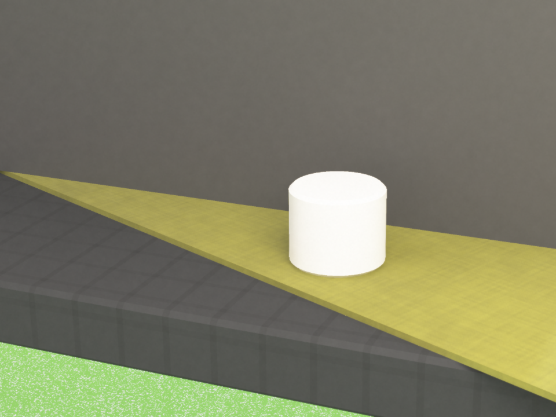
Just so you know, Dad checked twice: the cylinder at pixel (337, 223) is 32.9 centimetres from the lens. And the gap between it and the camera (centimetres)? 32.9 centimetres
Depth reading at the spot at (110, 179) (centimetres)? Approx. 41.2 centimetres
